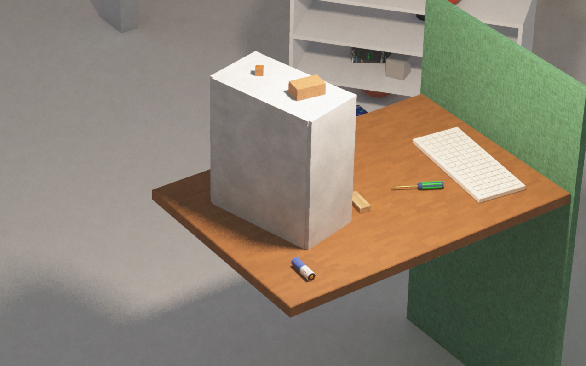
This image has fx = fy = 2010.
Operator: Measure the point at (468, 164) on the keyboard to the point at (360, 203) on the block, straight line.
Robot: 0.32m.
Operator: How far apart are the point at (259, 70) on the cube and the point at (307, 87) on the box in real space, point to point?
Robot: 0.15m.
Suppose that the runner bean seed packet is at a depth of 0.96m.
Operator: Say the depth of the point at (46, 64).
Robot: 6.69m.
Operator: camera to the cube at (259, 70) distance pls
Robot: 4.5m.
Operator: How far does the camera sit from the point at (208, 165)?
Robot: 6.18m.
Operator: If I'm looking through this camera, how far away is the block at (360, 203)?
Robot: 4.67m.
